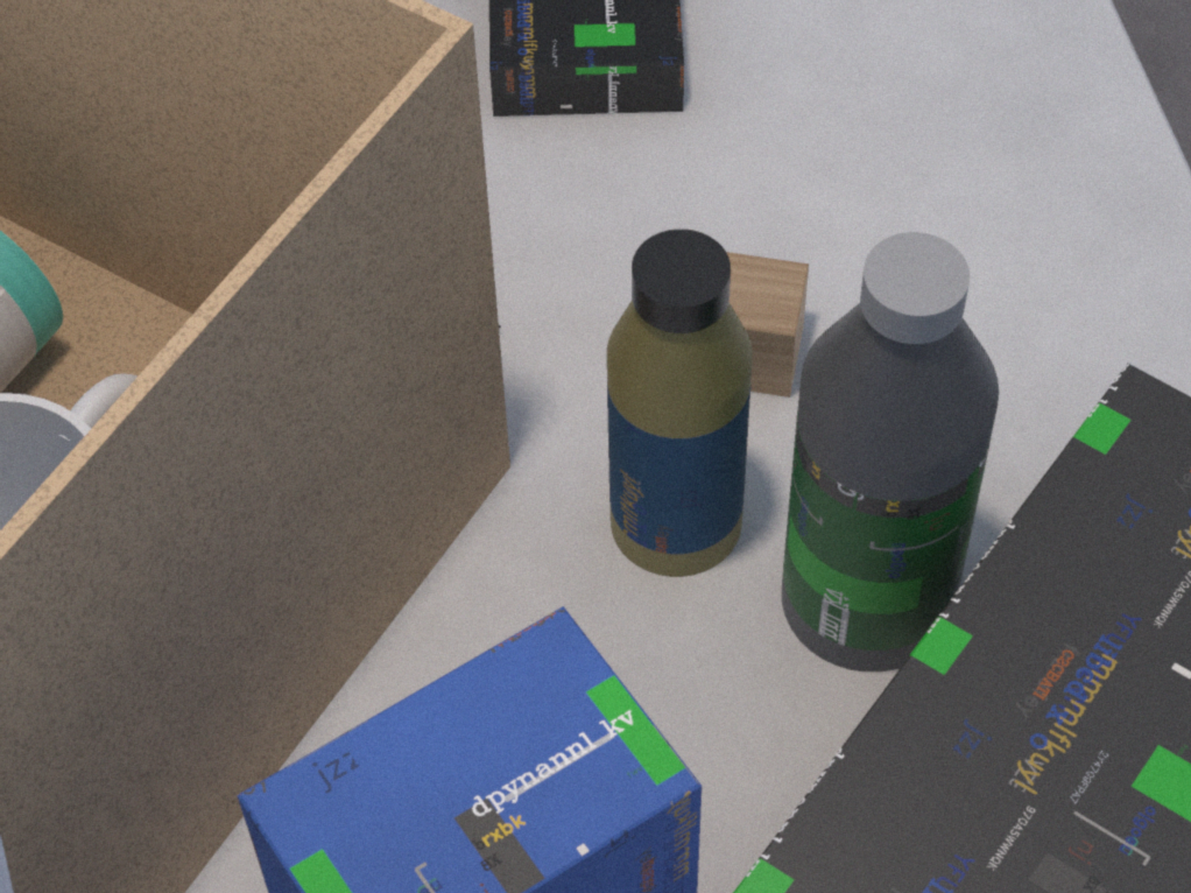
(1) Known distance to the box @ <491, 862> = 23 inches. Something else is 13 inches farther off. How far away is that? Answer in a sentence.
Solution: That comes to 36 inches.
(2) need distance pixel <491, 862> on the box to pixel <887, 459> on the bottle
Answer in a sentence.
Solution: It comes to 7.2 inches.
